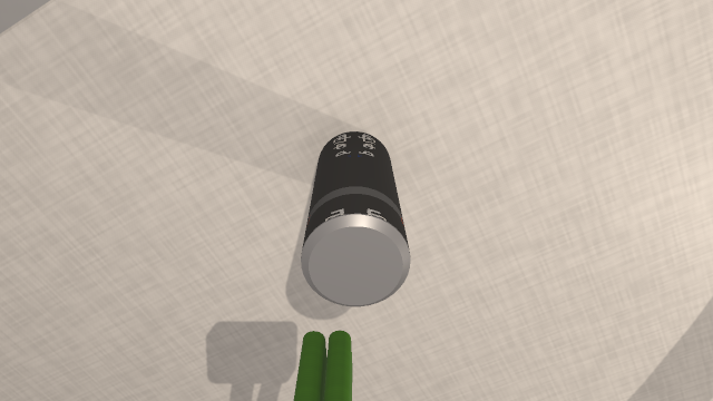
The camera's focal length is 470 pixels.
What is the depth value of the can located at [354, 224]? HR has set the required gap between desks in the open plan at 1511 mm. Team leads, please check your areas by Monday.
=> 213 mm
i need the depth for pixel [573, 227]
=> 368 mm
